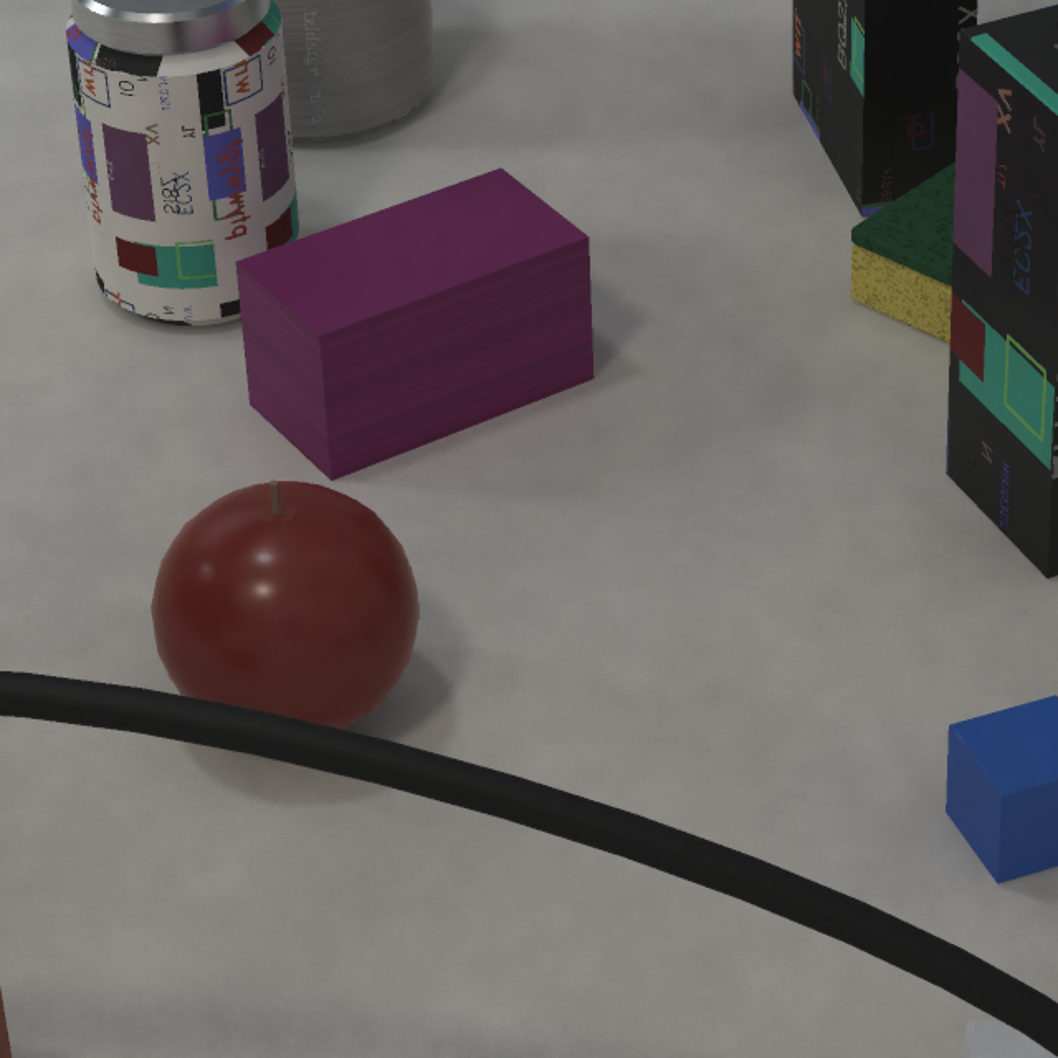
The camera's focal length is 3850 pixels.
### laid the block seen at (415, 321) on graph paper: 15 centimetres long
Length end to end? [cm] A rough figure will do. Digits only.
15

